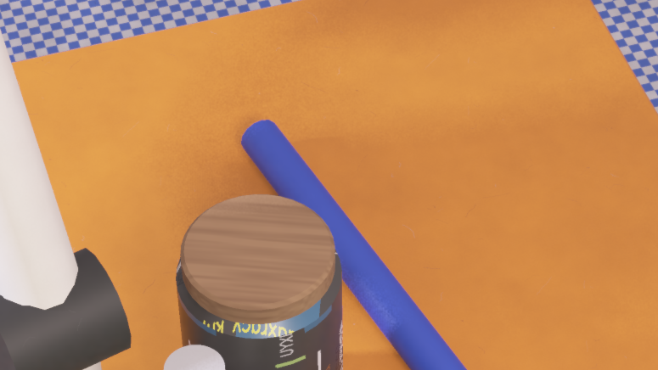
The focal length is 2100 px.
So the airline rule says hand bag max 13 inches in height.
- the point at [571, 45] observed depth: 53.8 inches
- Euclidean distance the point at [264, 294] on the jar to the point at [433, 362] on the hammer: 6.1 inches
